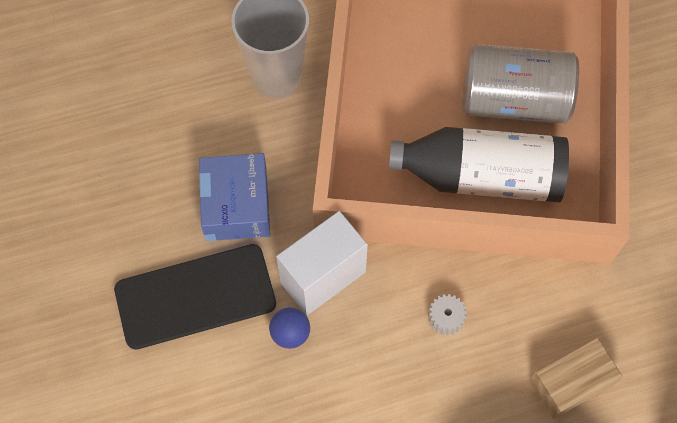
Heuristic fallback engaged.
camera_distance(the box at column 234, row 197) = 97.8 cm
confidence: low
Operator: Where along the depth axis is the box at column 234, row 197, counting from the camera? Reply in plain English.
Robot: The camera sees the box at column 234, row 197 at a depth of 106.1 cm.
